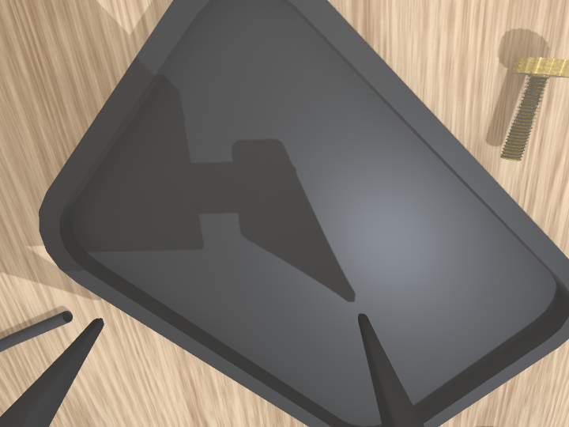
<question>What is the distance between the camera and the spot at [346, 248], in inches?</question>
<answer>Approximately 4.9 in.</answer>
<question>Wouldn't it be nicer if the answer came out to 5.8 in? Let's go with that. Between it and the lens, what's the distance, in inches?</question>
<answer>That's 4.9 in.</answer>
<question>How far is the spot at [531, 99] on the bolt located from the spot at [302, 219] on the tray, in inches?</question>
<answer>It's about 3 in.</answer>
